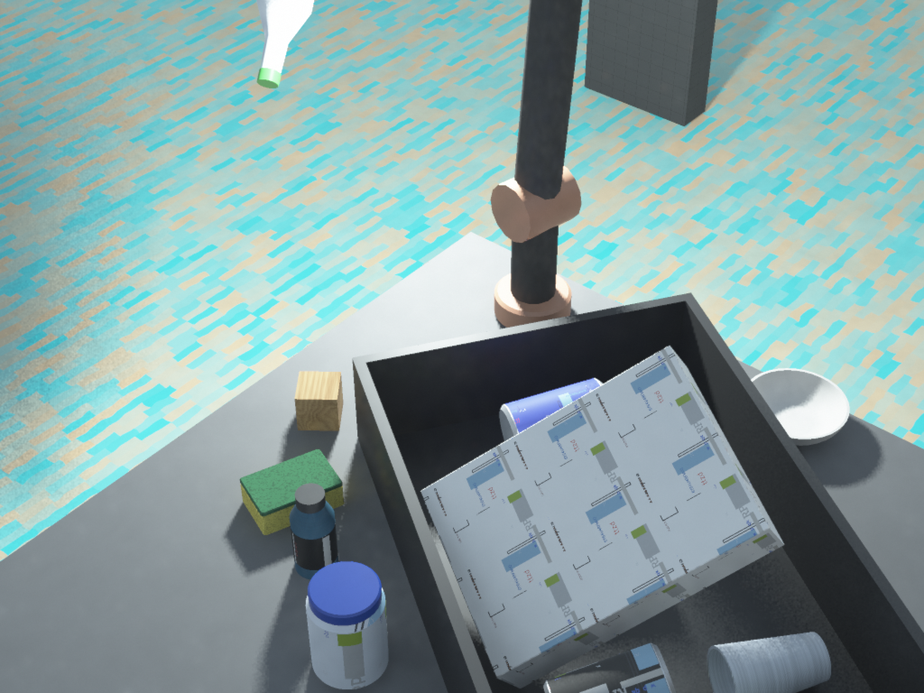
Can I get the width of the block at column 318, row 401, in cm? 5
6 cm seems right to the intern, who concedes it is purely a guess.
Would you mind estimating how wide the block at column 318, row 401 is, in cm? 5
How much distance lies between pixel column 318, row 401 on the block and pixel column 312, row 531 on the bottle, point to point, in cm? 23
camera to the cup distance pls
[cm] 136
